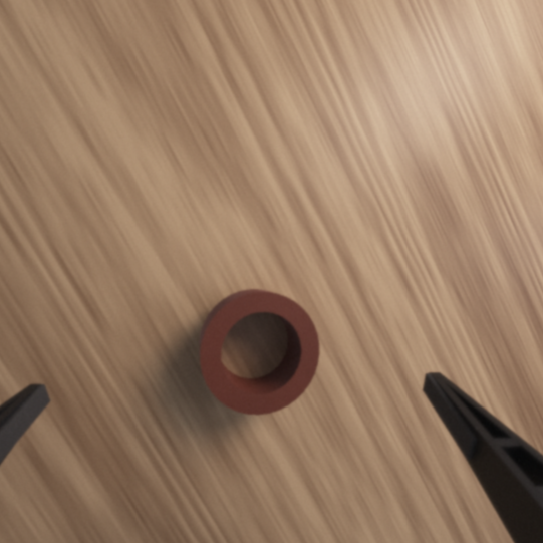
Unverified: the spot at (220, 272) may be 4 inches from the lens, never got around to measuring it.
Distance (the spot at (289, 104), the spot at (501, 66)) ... 5 inches
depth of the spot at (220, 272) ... 5.5 inches
